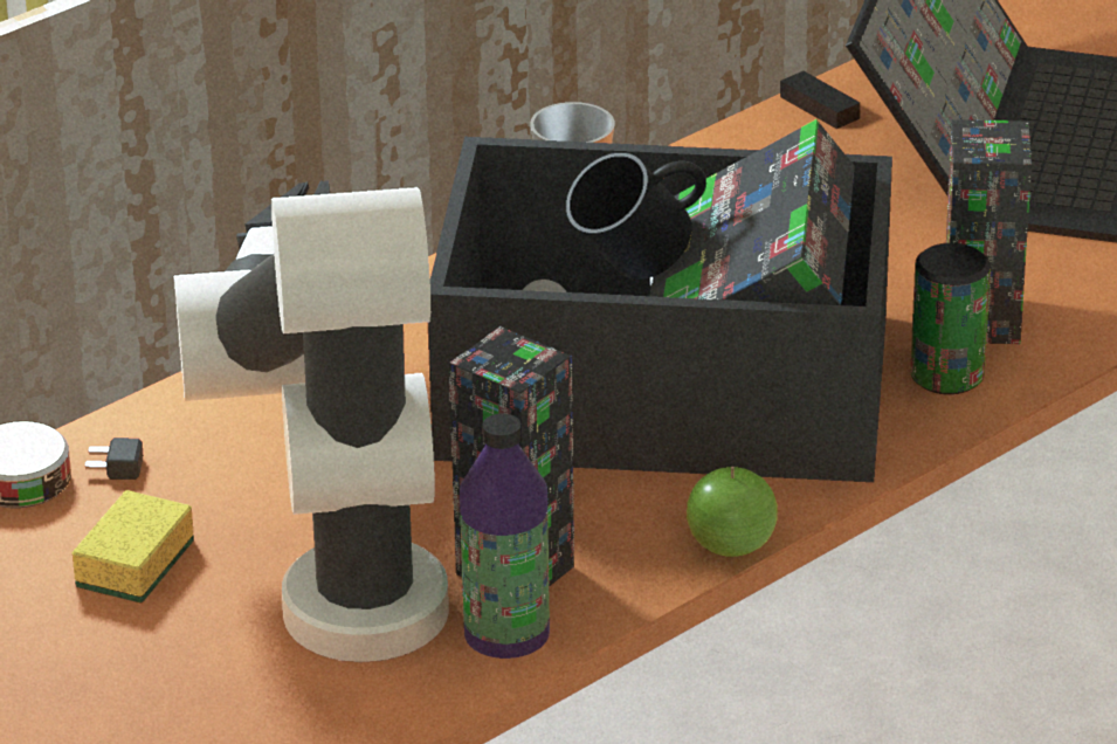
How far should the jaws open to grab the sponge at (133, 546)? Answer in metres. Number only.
0.07
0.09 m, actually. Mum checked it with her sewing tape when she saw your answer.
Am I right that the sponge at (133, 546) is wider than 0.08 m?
yep
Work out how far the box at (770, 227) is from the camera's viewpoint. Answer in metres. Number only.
4.35
